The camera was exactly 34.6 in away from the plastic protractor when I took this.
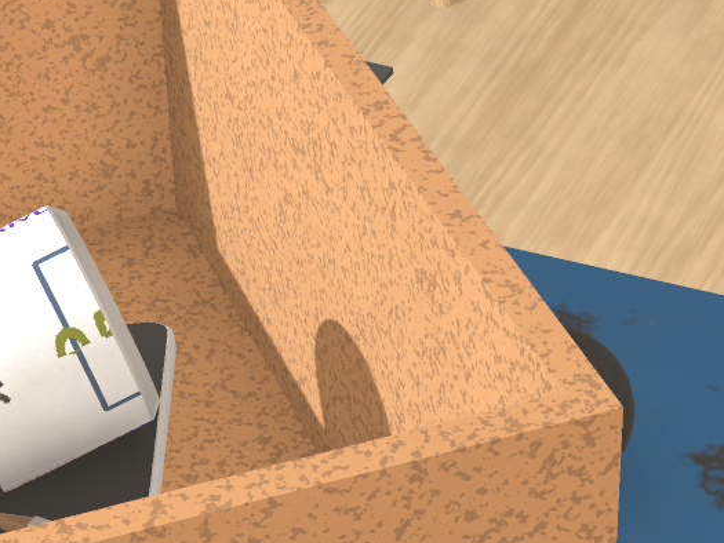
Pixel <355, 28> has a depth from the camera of 103.3 in.
